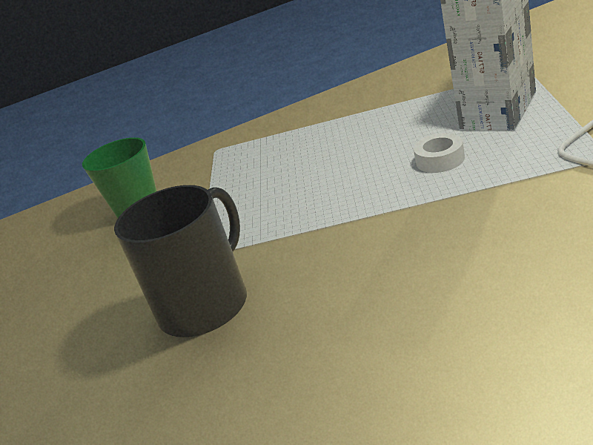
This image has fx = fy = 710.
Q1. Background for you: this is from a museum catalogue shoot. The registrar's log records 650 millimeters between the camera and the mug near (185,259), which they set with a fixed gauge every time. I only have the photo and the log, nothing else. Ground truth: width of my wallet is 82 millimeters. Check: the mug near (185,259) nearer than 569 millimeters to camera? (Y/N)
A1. N

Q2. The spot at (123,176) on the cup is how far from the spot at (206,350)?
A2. 308 millimeters

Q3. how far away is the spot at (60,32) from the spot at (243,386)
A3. Straight line: 3960 millimeters.

